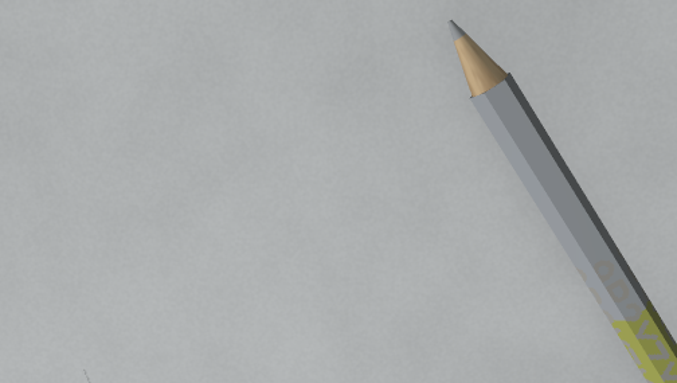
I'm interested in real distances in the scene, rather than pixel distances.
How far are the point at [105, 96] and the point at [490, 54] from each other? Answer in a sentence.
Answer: Between the point at [105, 96] and the point at [490, 54], the distance is 68 millimetres.
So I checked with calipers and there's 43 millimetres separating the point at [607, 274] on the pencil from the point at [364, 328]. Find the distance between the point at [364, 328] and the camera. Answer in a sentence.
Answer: The camera is separated from the point at [364, 328] by 147 millimetres.
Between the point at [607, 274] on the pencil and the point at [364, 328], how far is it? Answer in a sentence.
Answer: Taking depth into account, the point at [607, 274] on the pencil and the point at [364, 328] are 43 millimetres apart.
